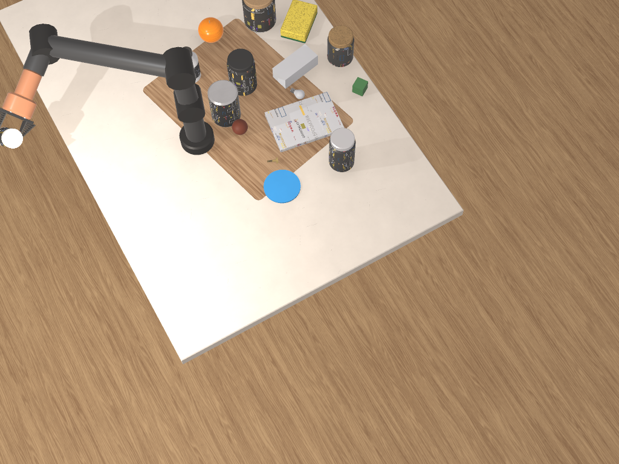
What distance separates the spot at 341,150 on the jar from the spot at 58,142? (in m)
1.52
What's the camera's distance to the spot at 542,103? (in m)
3.52
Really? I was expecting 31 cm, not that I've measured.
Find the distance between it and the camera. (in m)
3.52
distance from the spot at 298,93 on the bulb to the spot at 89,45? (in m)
0.55
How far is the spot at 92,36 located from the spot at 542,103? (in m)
1.7
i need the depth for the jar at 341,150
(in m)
2.3
